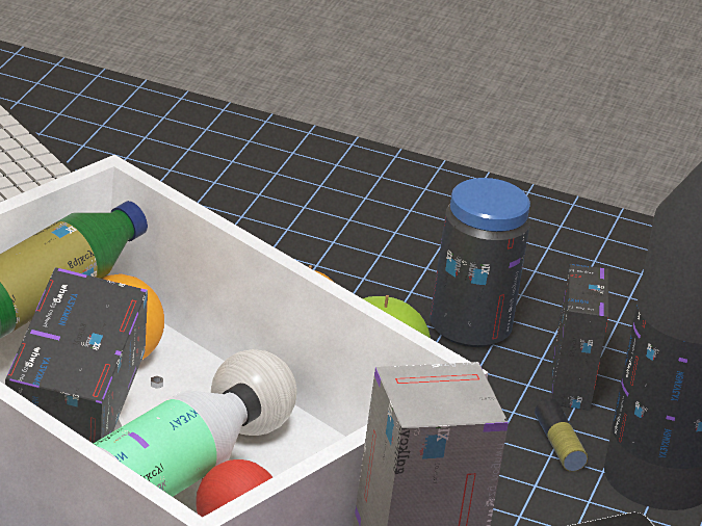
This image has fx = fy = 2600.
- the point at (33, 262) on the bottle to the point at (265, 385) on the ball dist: 0.2 metres
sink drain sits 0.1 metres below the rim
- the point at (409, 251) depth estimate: 2.3 metres
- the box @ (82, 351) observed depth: 1.9 metres
